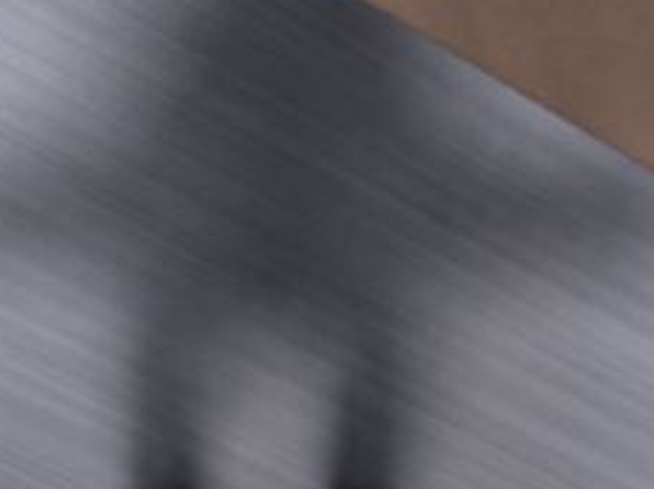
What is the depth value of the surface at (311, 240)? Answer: Somewhere near 4 inches.
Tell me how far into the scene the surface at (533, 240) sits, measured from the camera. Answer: It's 4.1 inches away.
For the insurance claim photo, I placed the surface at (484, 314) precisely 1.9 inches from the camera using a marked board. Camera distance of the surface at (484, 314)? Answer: You said it's 1.9 inches.
